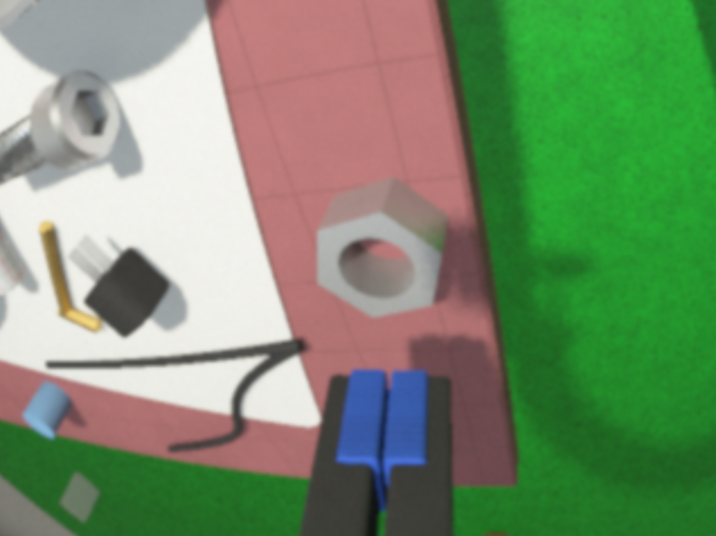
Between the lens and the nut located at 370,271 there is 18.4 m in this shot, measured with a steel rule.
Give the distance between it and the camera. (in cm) That 18.4 m doesn't fit this picture. I'd estimate 18.4 cm.
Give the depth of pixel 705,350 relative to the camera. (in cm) 111 cm.
